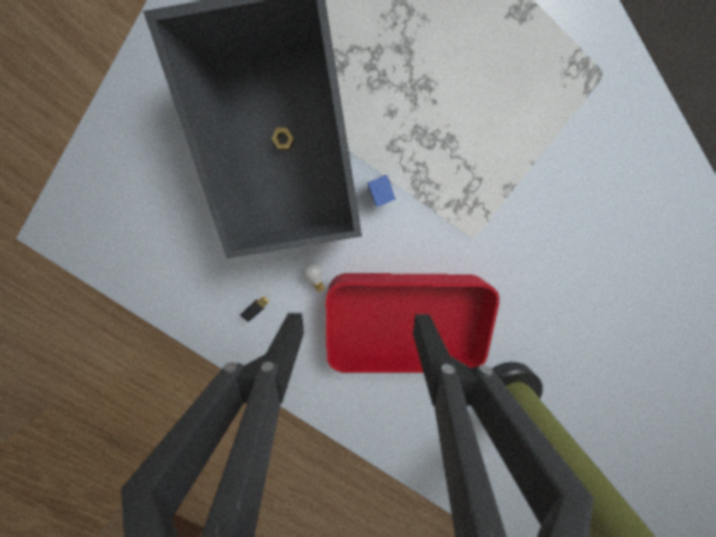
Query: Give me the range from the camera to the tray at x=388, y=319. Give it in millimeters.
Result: roughly 359 millimeters
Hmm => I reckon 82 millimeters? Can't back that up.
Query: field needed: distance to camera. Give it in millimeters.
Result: roughly 359 millimeters
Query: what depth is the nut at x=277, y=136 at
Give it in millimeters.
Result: roughly 274 millimeters
